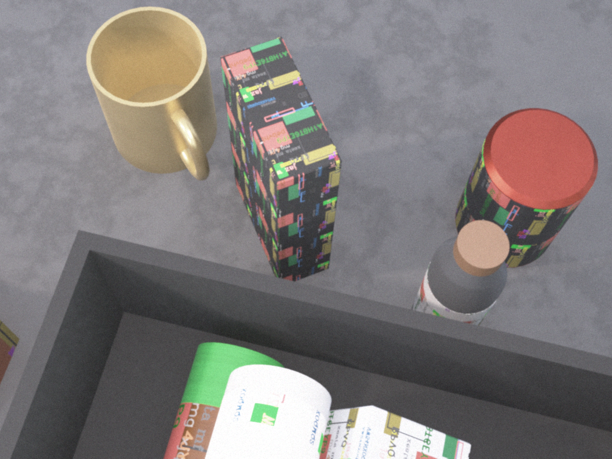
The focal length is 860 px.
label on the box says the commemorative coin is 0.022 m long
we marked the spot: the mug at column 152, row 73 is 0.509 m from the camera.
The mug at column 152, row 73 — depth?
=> 0.509 m
